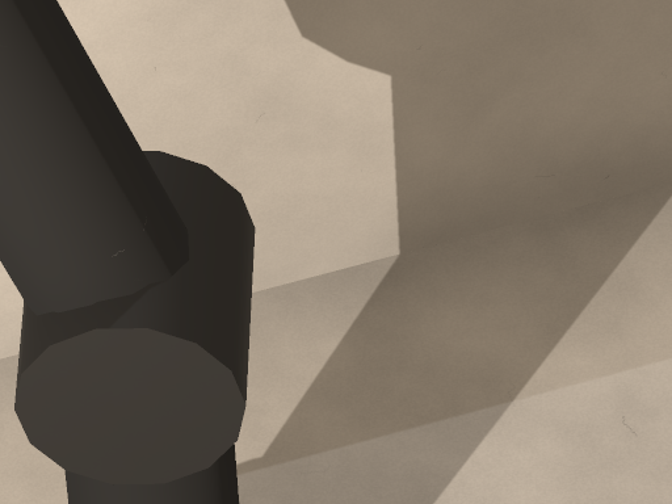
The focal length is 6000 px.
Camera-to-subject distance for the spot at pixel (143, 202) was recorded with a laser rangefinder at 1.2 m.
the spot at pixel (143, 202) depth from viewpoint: 1.2 m.
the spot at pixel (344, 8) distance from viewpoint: 1.4 m.
